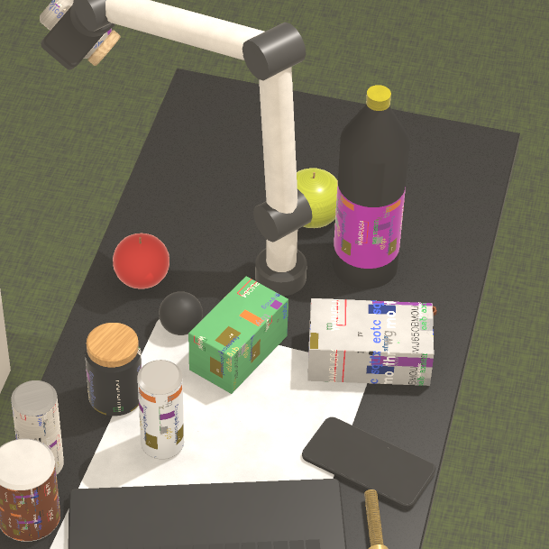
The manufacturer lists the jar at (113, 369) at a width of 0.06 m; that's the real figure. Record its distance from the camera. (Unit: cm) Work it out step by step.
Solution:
True size = 6.0 cm (your figure)
Endpoints: (86, 369), (140, 369)
Size in pixels = 140 - 86 = 54 px
Focal length ≈ 1910 px
Depth = focal length · true size / size in pixels = 1910 · 6.0 / 54 = 212.2 cm
